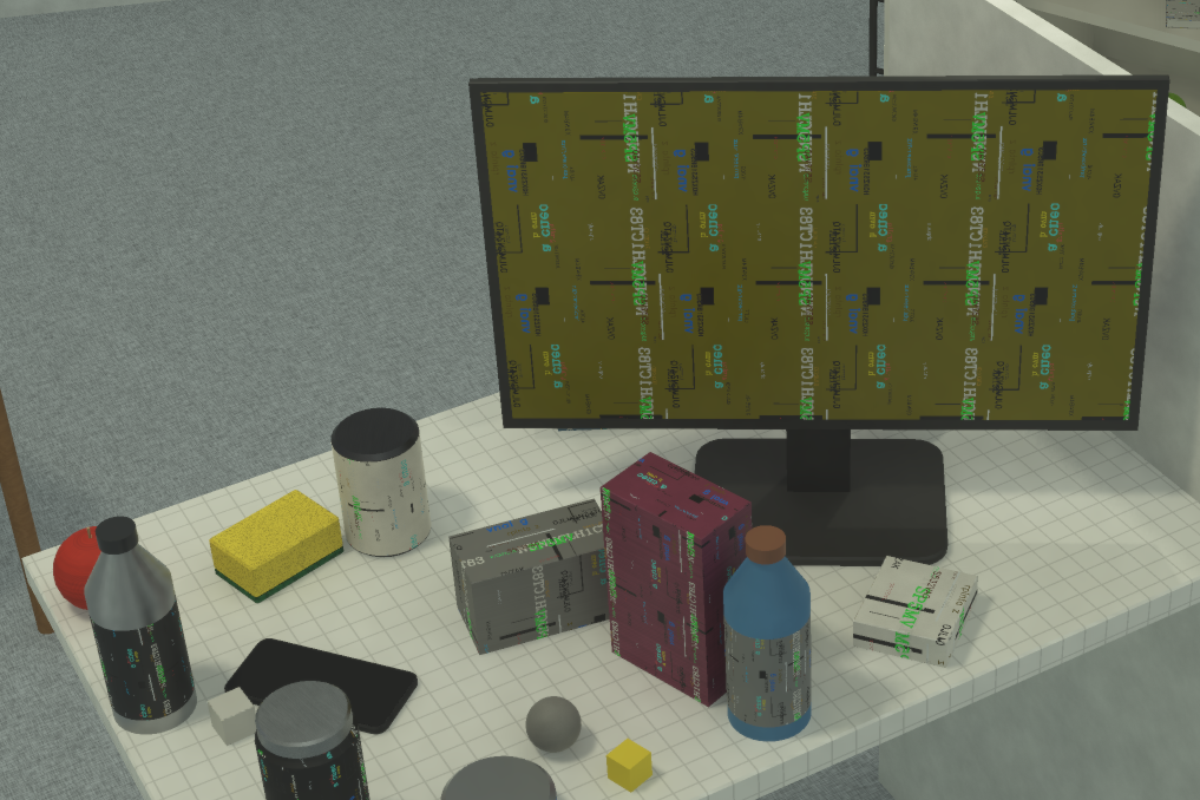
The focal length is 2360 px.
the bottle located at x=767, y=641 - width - 0.06 m
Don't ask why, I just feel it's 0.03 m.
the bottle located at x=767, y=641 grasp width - 0.06 m
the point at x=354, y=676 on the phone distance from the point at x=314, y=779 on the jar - 0.23 m
